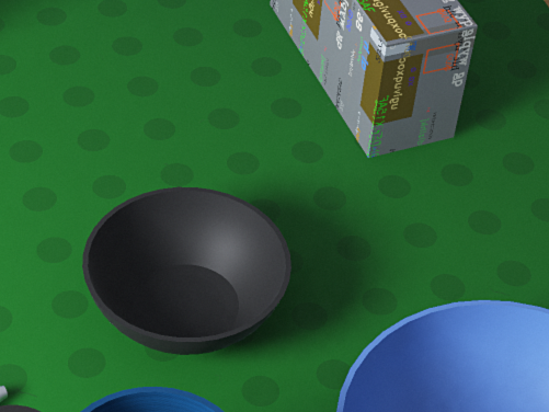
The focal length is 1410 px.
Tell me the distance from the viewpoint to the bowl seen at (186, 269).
83.9 cm
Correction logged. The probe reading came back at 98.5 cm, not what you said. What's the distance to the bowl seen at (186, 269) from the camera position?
98.5 cm
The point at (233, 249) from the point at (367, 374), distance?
15.9 cm
